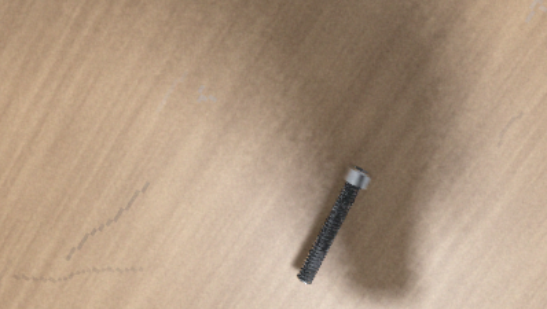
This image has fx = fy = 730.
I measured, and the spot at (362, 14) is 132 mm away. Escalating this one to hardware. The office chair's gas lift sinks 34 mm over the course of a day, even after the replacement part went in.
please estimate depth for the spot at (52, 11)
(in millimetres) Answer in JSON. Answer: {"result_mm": 125}
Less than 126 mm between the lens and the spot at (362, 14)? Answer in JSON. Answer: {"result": false}
